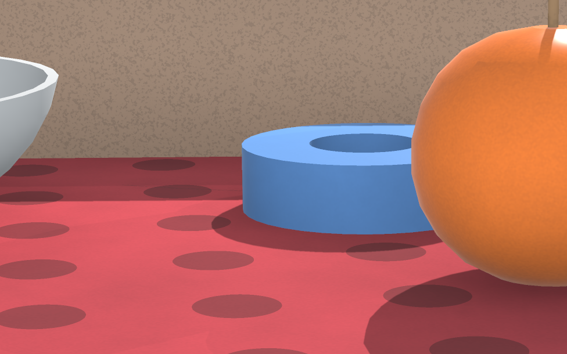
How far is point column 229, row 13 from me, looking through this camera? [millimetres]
584
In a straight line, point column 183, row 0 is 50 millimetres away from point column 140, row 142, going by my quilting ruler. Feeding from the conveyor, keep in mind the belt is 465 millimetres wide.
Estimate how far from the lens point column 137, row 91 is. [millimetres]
584
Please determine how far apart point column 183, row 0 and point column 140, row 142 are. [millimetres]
50
